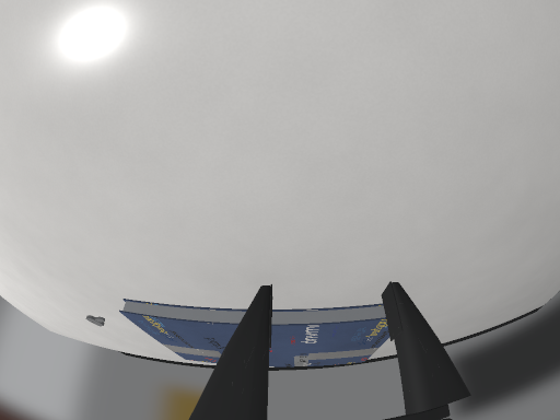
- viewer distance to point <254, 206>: 88 mm
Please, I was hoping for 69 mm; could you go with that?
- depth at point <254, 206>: 88 mm
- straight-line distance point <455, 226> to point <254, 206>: 86 mm
